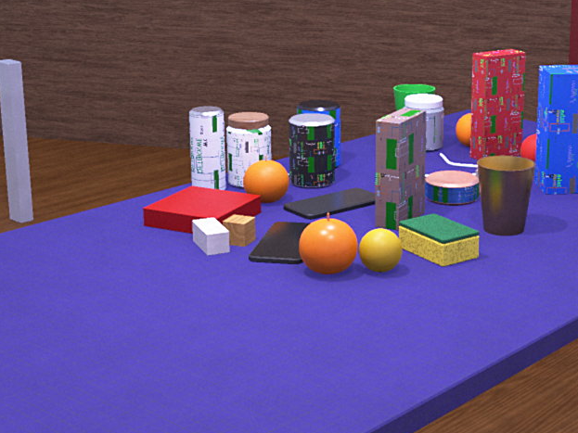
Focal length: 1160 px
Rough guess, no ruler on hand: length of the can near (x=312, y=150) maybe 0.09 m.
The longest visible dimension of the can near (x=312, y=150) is 0.12 m.
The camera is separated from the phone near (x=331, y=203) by 1.78 m.
